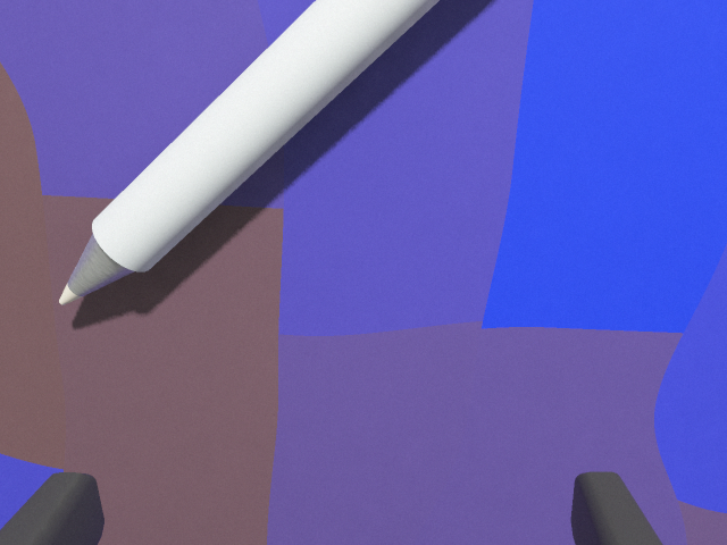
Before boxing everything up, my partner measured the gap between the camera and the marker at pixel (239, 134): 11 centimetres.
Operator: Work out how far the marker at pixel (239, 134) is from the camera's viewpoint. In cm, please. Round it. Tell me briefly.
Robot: The camera is separated from the marker at pixel (239, 134) by 11 centimetres.
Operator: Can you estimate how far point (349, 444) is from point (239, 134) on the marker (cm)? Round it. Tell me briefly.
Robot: From point (239, 134) on the marker to point (349, 444) it is 7 centimetres.
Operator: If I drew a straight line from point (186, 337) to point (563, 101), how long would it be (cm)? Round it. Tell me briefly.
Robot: In the real scene, point (186, 337) and point (563, 101) are separated by 8 centimetres, point to point.
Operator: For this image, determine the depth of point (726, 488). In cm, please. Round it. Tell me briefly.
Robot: The camera is separated from point (726, 488) by 14 centimetres.
